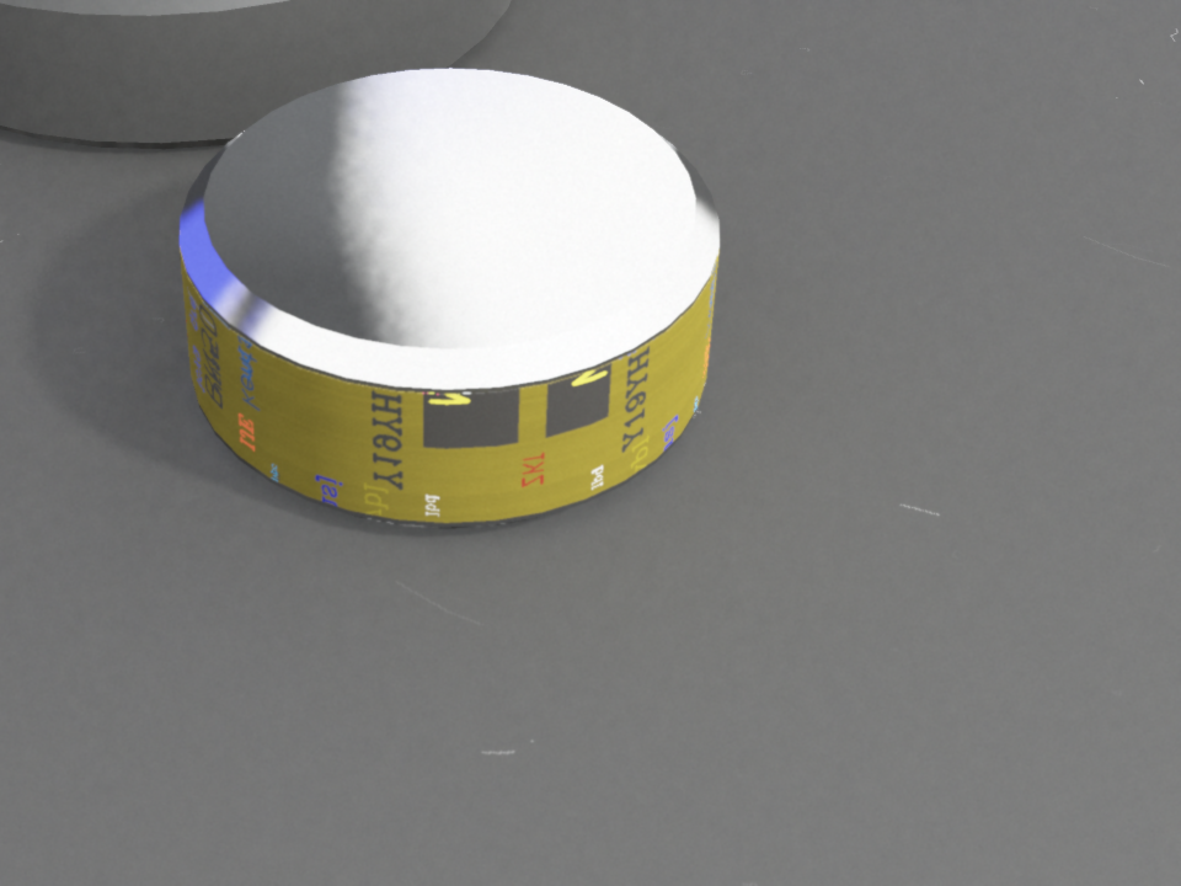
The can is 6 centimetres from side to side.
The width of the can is 6 centimetres.
